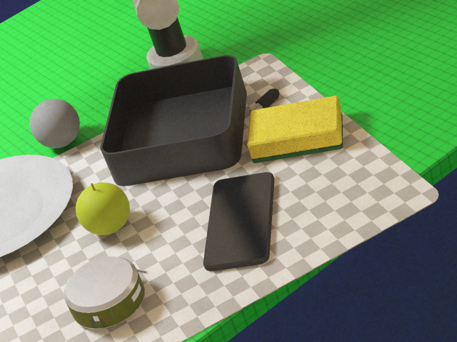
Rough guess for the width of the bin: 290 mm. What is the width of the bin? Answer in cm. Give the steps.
Distance from the camera ≈ 137.1 cm
Edge pixels: (103, 133), (245, 108)
Apparent size = √((245 − 103)² + (133 − 108)²) = 144 px
Focal length ≈ 1070 px
Real size = distance from the camera × apparent size ÷ focal length = 137.1 × 144 ÷ 1070 = 18.5 cm
